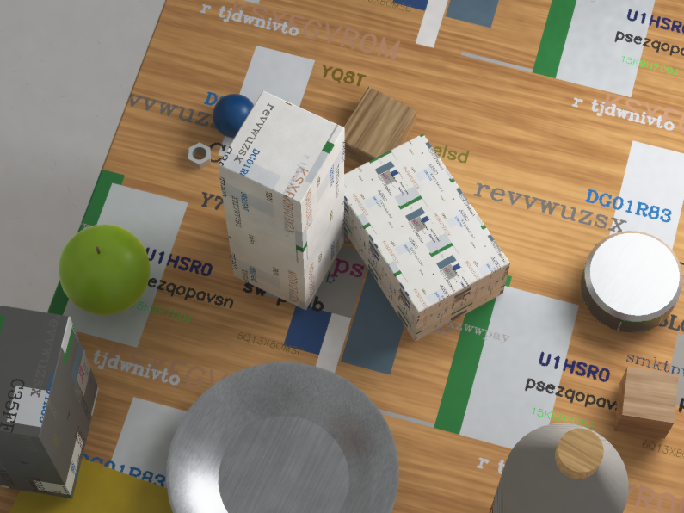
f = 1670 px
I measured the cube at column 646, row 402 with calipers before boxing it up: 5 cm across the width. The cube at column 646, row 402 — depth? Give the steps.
Actual span = 5.0 cm (given)
Edges: (618, 398), (675, 407)
Span in pixels = √((675 − 618)² + (407 − 398)²) = 58 px
Depth = focal length × actual span ÷ span in pixels = 1670 × 5.0 ÷ 58 = 144.0 cm
